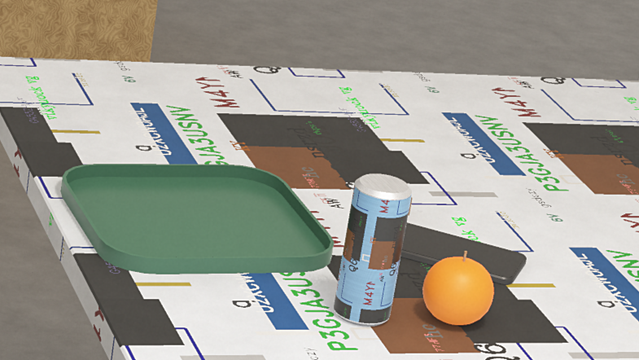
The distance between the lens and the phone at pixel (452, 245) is 236 cm.
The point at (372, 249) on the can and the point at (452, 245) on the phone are 24 cm apart.
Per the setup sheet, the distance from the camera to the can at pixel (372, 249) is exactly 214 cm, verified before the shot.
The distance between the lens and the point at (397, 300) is 224 cm.
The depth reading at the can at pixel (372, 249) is 214 cm.
